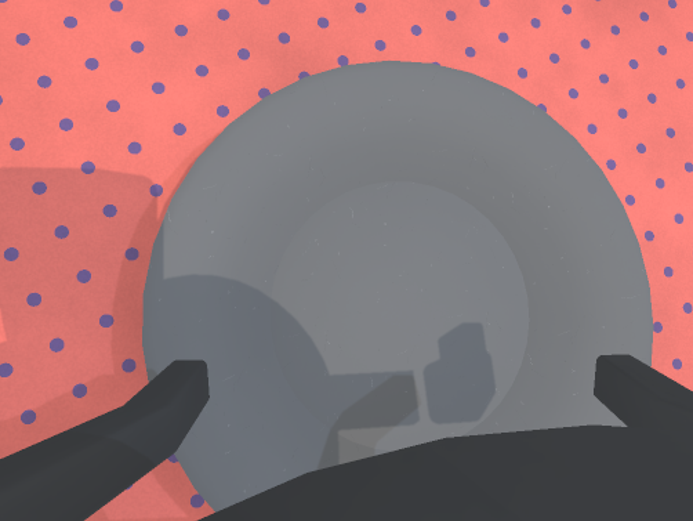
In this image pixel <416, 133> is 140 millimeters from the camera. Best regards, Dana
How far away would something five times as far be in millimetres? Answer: 700
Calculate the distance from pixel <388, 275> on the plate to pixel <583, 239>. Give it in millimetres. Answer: 59
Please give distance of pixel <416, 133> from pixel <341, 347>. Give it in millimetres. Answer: 65
